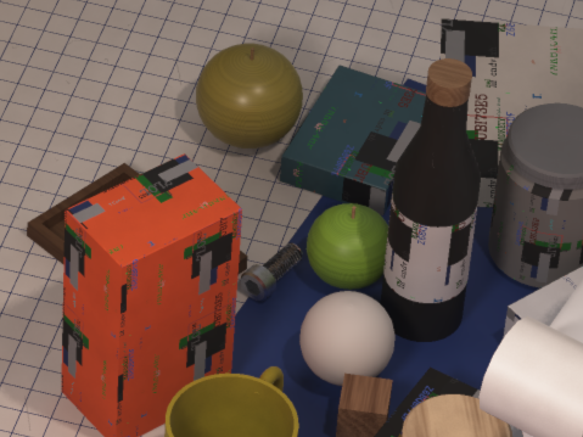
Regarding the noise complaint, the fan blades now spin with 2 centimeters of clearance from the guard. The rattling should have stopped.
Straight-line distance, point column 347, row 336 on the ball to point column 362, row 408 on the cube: 5 centimeters.
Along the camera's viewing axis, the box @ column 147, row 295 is 238 centimeters out.
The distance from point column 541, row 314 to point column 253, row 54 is 31 centimeters.
